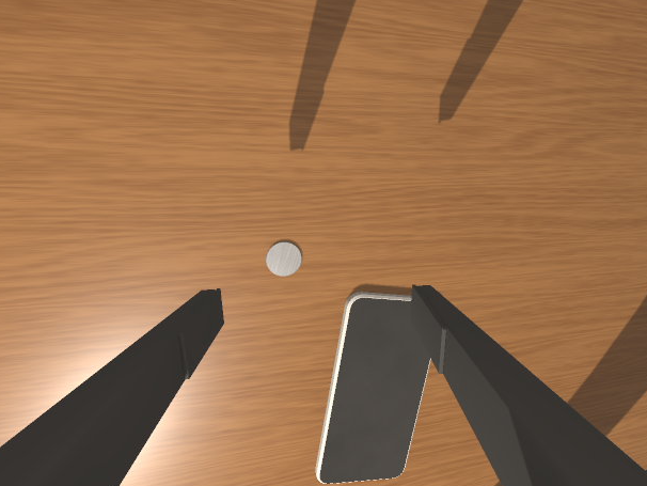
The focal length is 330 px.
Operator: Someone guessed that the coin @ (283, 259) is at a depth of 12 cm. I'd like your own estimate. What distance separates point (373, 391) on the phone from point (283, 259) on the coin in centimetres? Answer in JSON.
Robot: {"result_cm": 12.6}
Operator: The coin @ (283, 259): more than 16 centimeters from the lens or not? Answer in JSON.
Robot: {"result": true}
